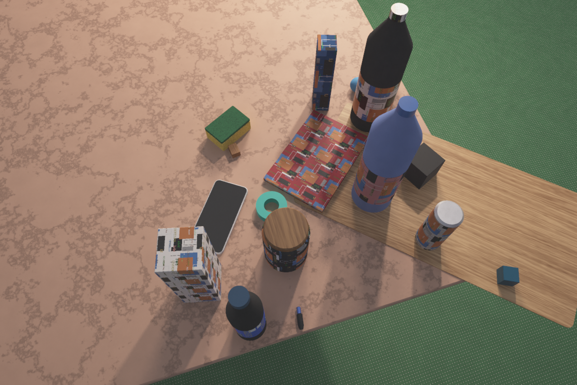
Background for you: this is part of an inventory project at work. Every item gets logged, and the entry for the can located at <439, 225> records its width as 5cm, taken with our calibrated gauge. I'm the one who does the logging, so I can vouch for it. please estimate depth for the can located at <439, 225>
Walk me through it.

Real size = 5.0 cm (from the question)
Edges: (428, 215), (449, 235)
Size in pixels = √((449 − 428)² + (235 − 215)²) = 29 px
Focal length ≈ 420 px
Distance from the camera = focal length × real size / size in pixels = 420 × 5.0 / 29 = 72.4 cm
